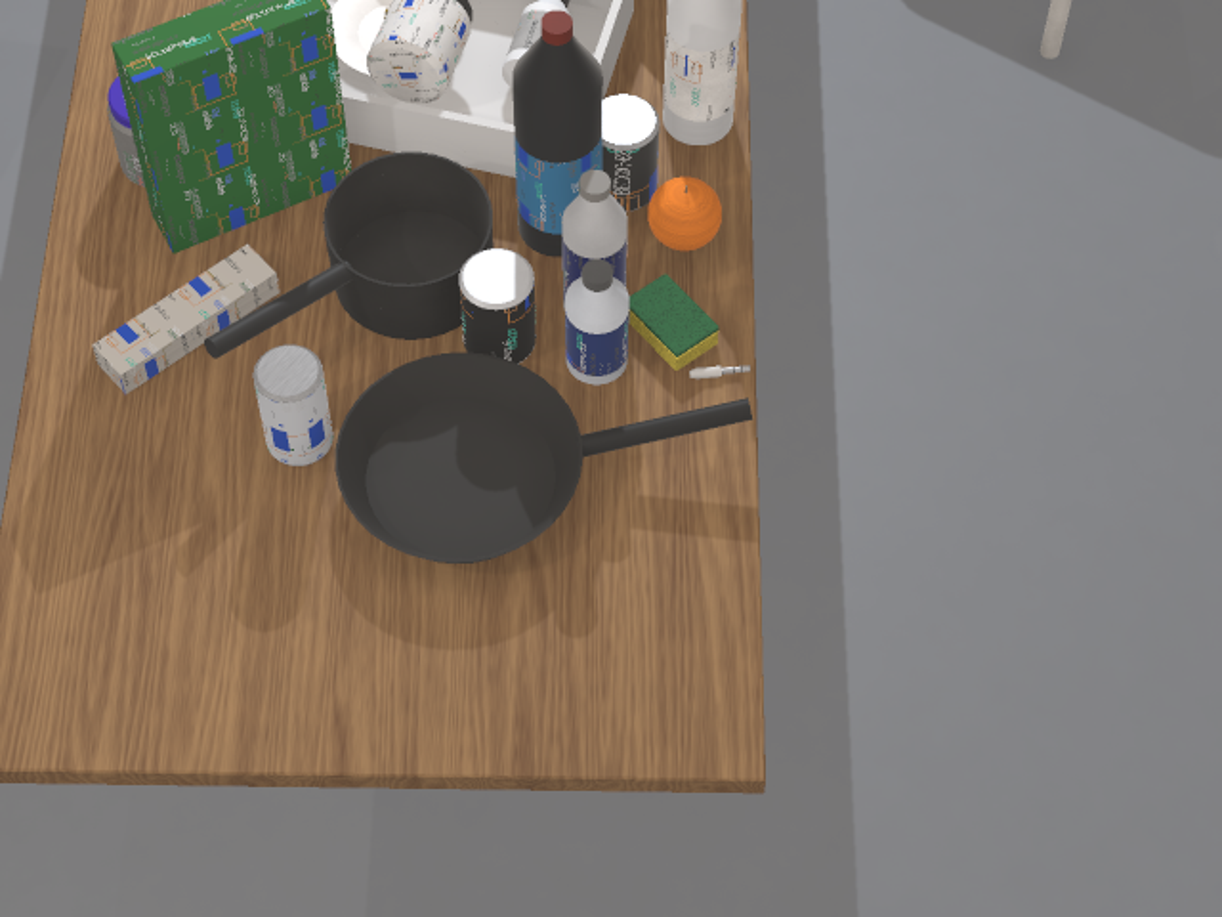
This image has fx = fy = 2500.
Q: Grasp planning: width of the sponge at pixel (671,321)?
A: ~0.06 metres
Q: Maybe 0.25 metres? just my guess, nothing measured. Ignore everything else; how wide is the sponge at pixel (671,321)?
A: ~0.06 metres
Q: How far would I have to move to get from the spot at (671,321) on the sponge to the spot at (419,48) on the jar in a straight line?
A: ~0.39 metres
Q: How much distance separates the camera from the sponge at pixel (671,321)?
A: ~2.52 metres
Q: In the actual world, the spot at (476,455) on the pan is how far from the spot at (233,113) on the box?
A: ~0.41 metres
